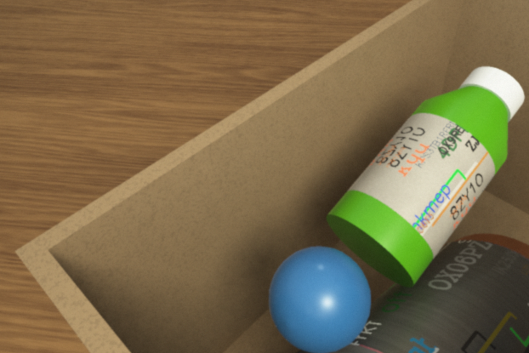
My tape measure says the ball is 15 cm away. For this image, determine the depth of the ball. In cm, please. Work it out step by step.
Distance = 15.0 cm (your figure)
No estimate is needed, so the answer is 15.0 cm.
